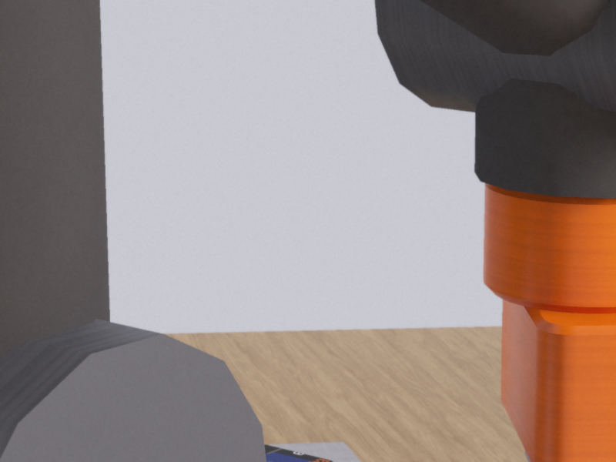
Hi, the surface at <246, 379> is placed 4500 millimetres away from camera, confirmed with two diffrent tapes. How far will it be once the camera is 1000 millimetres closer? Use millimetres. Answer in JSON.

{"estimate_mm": 3500}

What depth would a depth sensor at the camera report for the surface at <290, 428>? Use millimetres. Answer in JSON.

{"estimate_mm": 4144}

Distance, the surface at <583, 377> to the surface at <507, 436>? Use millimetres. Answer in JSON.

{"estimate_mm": 3567}

